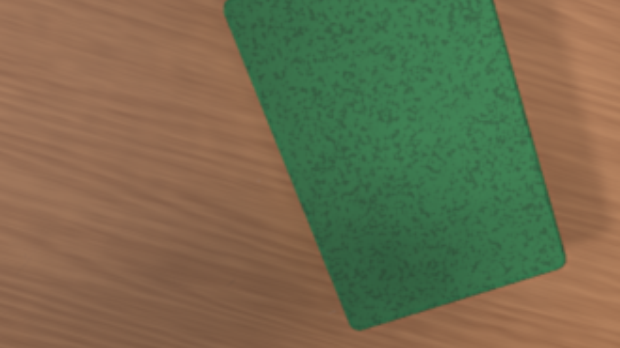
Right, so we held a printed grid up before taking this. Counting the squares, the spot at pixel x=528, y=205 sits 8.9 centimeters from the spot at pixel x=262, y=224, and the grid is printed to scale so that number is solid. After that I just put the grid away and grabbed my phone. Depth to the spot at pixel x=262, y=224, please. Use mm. 268 mm
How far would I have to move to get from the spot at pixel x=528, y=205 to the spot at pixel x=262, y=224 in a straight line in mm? 89 mm
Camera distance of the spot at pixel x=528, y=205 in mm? 233 mm
